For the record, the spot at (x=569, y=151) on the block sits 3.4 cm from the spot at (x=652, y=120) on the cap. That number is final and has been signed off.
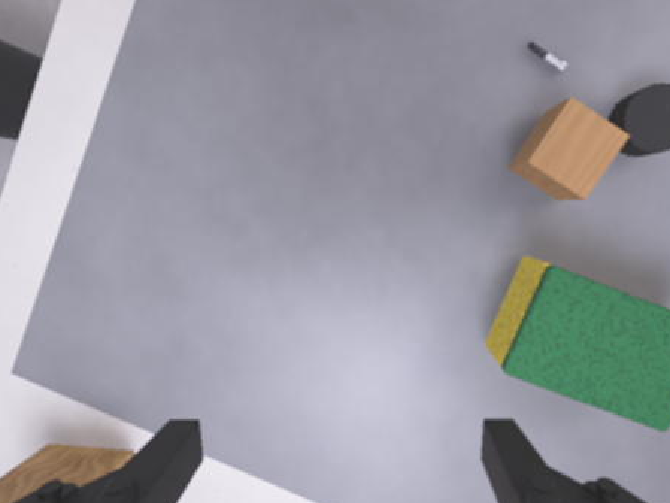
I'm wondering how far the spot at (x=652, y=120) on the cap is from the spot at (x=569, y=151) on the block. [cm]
3.4

